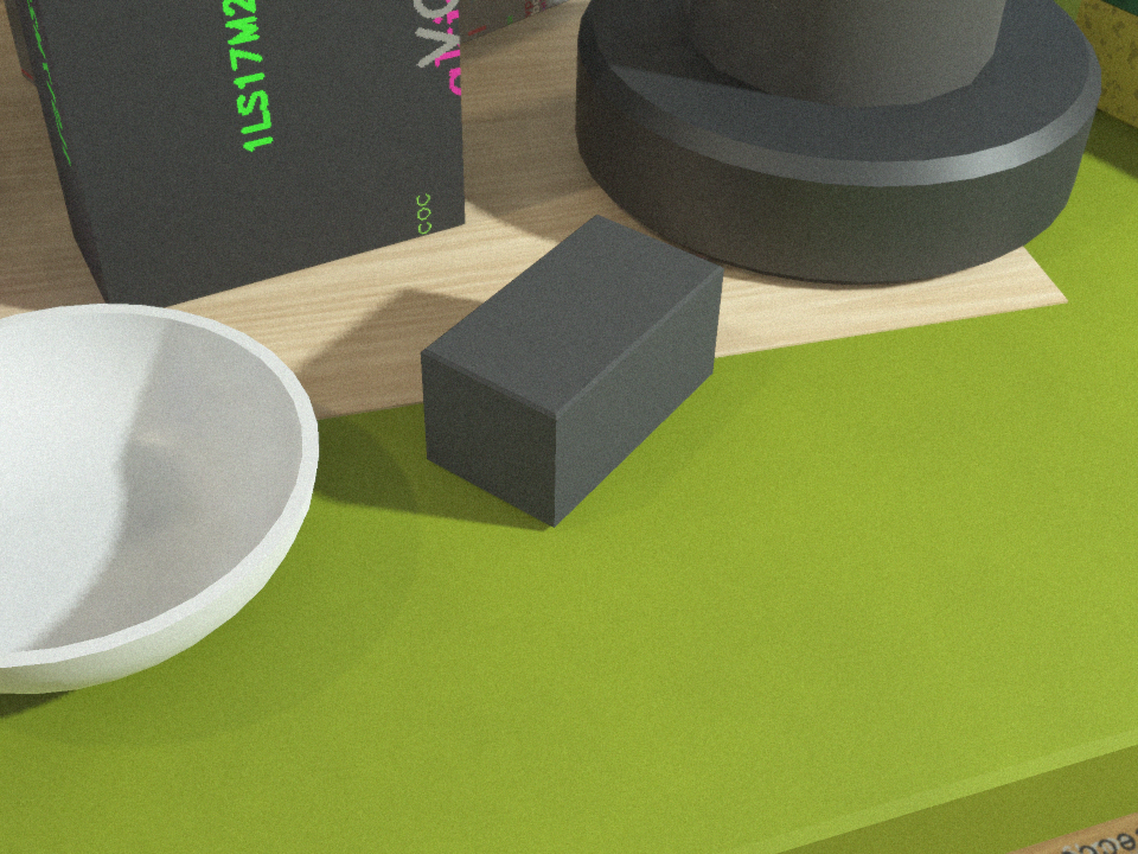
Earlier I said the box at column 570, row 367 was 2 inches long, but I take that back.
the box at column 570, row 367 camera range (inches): 11
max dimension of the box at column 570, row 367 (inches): 3
